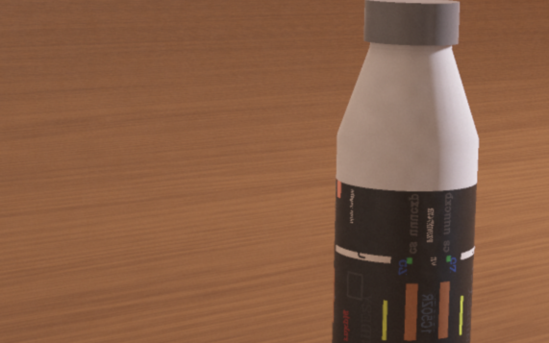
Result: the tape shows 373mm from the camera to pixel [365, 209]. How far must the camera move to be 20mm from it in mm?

353mm.

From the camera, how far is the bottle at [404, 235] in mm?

370mm.

